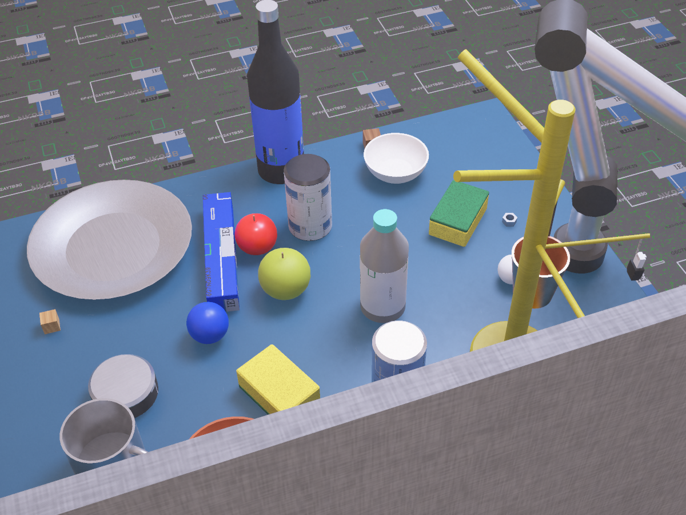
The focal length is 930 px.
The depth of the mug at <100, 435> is 1164 mm.
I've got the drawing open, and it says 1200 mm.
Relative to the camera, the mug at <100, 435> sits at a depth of 1200 mm.
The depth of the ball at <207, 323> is 1260 mm.
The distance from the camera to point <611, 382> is 615 mm.
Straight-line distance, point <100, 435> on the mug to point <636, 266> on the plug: 705 mm.
